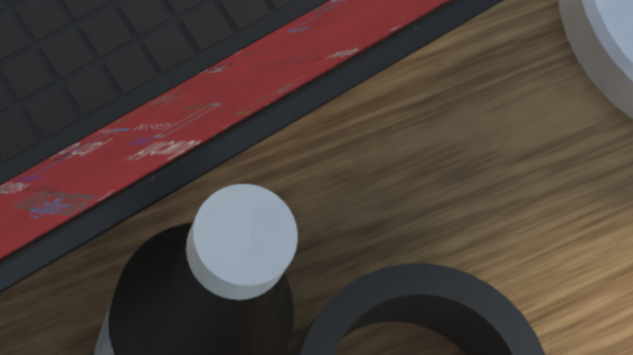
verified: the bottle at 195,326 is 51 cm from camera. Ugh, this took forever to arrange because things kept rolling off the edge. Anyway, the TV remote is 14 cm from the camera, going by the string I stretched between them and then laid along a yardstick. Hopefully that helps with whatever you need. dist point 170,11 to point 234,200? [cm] 23.1 cm
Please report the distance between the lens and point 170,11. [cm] 69.1 cm
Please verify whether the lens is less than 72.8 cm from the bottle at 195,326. Yep
